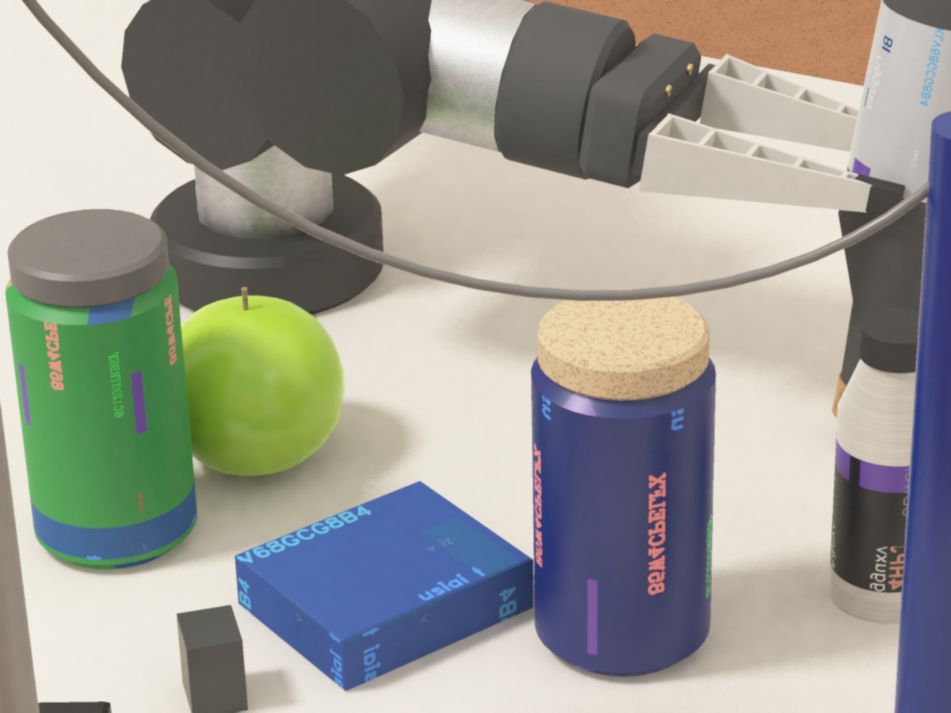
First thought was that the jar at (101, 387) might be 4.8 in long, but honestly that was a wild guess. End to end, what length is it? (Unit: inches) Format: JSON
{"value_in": 5.9}
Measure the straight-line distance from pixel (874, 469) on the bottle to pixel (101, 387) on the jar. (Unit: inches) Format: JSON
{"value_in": 12.2}
